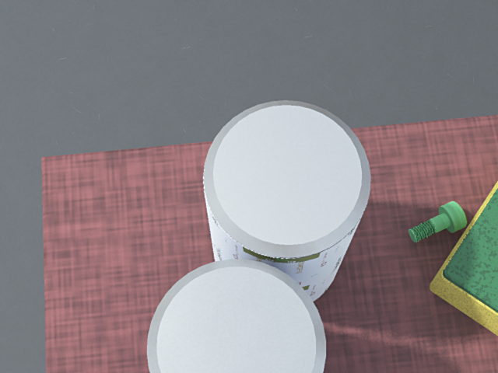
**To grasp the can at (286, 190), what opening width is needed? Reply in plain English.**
The can at (286, 190) measures 6.5 cm across.

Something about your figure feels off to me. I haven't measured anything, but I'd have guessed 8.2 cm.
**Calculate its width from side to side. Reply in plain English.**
Width-wise, the can at (286, 190) comes in at 6.5 cm.

